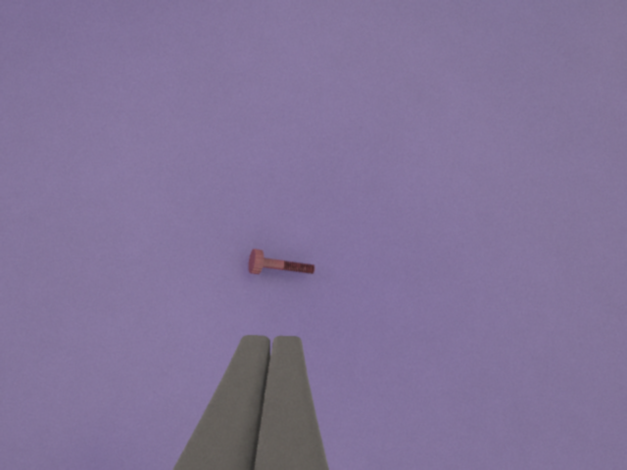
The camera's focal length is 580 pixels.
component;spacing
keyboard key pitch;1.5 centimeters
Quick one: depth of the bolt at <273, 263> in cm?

About 28.1 centimeters from the camera.

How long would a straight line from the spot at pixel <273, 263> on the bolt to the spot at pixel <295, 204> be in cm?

About 4.2 centimeters.

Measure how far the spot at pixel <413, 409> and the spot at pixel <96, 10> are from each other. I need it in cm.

approx 26.2 centimeters

